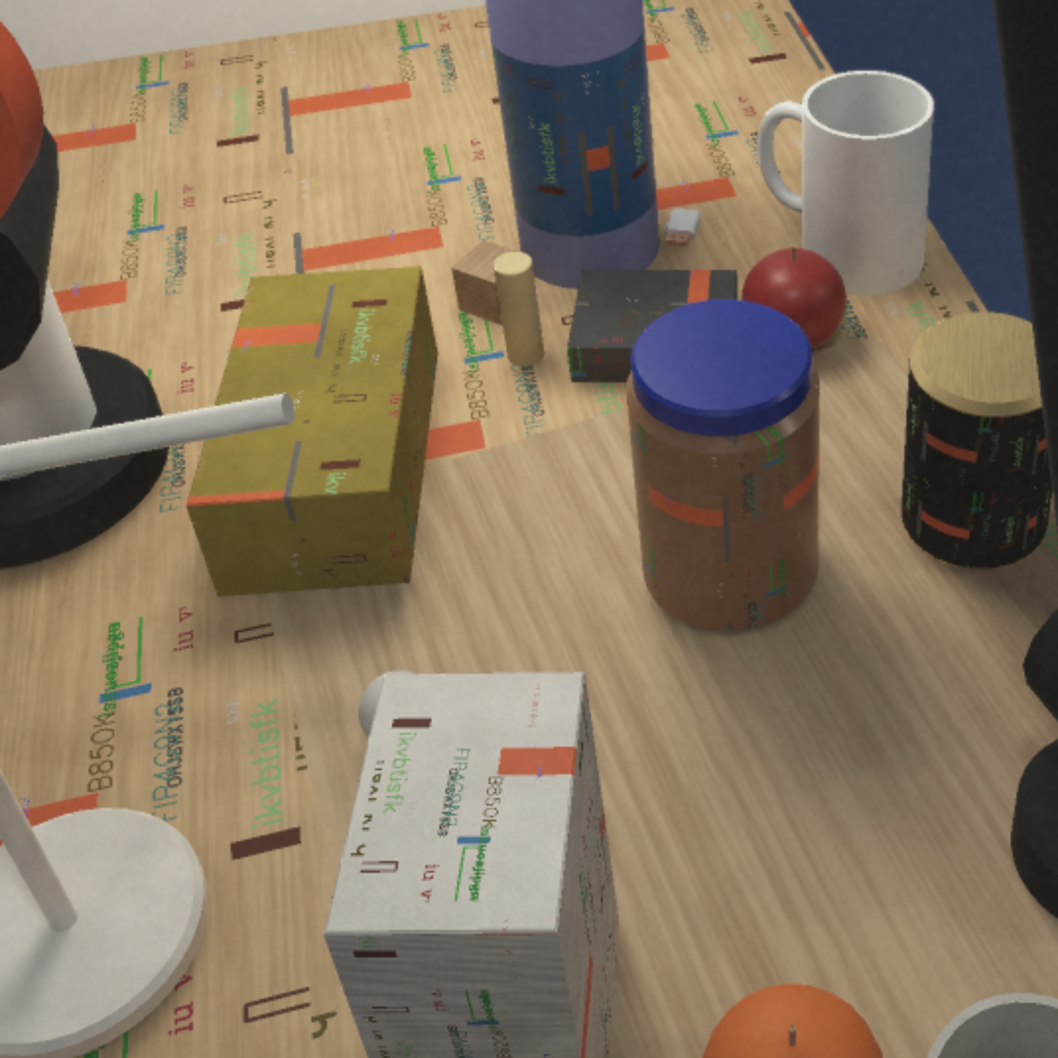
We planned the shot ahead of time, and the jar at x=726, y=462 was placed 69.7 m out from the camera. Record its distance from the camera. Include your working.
69.7 m can't be right, so I'll go by the picture.
Actual span ~ 8.3 cm
Opposite edges: (633, 464), (818, 464)
Span in pixels = 818 - 633 = 185 px
Focal length ~ 1560 px
Distance = focal length * actual span / span in pixels = 1560 * 8.3 / 185 = 70.0 cm
